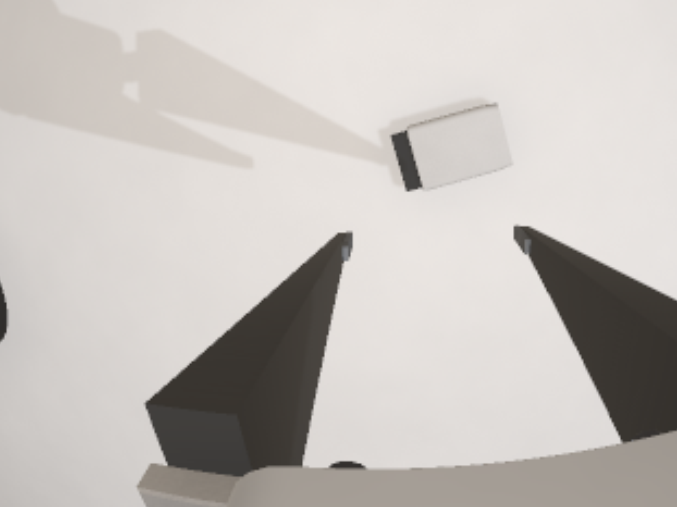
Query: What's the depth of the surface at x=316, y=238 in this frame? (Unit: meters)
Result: Around 0.224 meters
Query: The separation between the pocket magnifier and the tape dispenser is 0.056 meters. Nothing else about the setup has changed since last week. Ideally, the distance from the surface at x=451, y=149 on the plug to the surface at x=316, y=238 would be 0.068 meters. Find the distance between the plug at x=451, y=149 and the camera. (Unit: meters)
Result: Around 0.193 meters
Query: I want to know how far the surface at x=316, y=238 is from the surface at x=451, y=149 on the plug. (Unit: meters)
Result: Around 0.075 meters
